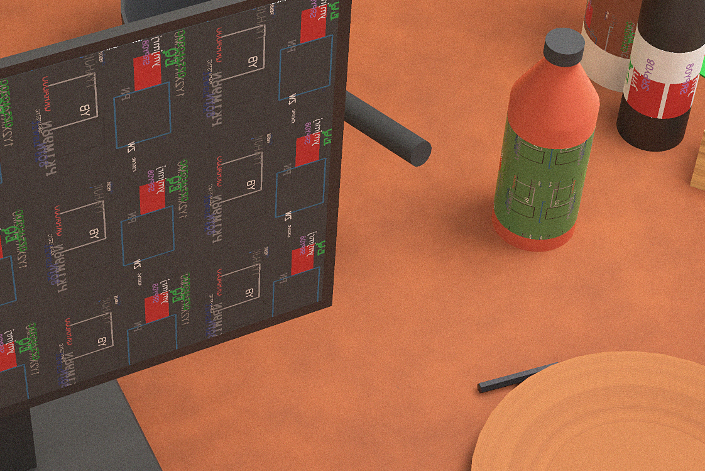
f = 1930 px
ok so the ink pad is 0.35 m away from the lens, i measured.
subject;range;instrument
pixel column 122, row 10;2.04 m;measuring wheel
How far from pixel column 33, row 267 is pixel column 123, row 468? It comes to 0.29 m.
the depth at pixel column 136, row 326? 1.67 m from the camera.
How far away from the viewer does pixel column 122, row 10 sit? The answer is 2.04 m.
